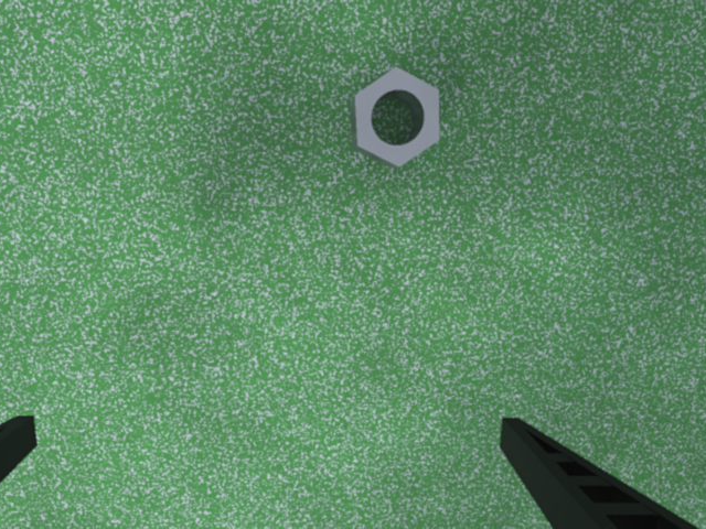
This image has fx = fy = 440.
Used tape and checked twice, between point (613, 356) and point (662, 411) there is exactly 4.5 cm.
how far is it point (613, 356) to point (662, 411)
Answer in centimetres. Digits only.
4.5
